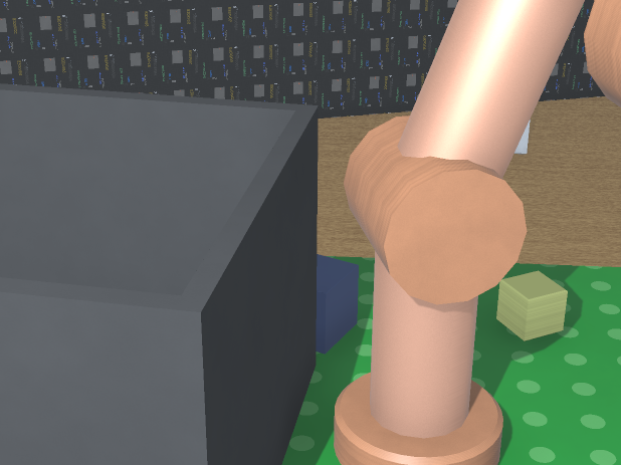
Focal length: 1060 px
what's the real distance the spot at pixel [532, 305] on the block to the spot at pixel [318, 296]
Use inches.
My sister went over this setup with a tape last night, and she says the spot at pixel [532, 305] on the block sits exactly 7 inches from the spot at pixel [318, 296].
7 inches
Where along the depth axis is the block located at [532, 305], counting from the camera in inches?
34.3 inches
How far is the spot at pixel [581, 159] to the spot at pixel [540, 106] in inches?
22.1 inches
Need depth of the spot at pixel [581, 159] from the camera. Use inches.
147.3 inches
